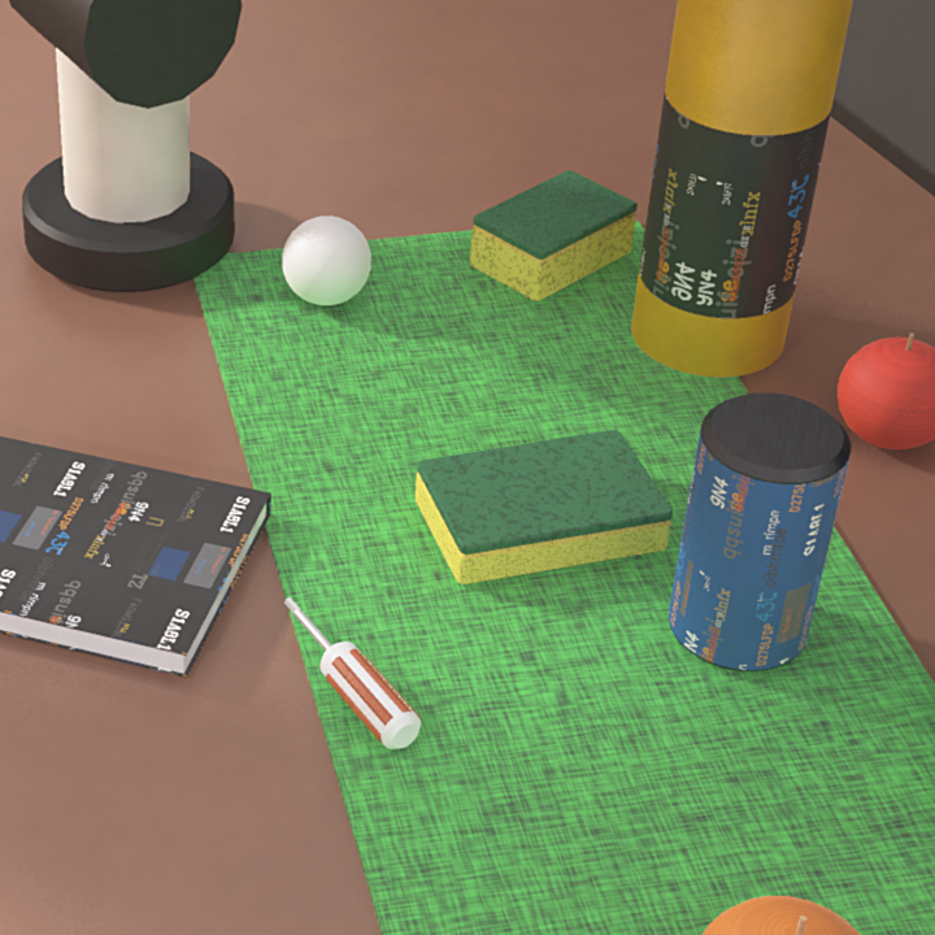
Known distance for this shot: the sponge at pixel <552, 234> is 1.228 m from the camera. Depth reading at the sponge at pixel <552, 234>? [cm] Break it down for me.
Depth = 122.8 cm (as stated)
There's nothing to calculate: the depth is 122.8 cm.
